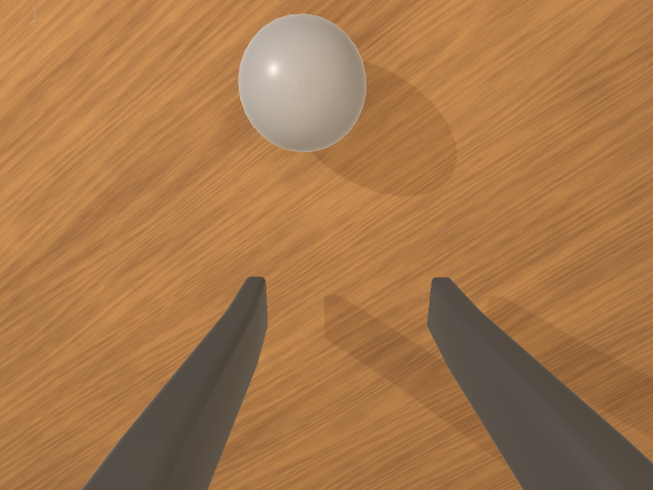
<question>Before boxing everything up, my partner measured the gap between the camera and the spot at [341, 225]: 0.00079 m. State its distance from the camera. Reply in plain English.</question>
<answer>That 0.00079 m doesn't fit this picture. I'd estimate 0.169 m.</answer>
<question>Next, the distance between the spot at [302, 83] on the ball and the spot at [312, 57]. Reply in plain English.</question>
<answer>Looks like 0.008 m.</answer>
